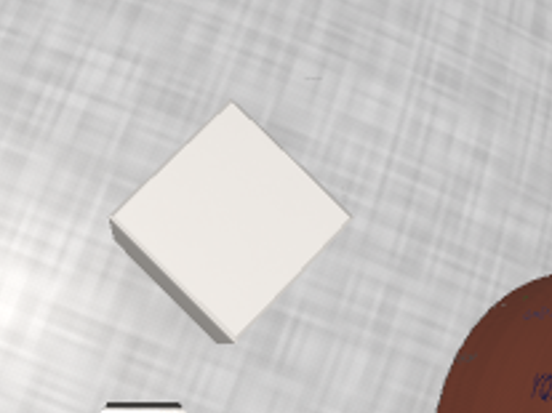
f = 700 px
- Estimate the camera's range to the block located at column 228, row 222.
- 0.117 m.
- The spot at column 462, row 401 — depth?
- 0.134 m.
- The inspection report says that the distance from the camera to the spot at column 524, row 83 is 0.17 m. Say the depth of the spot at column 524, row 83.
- 0.17 m.
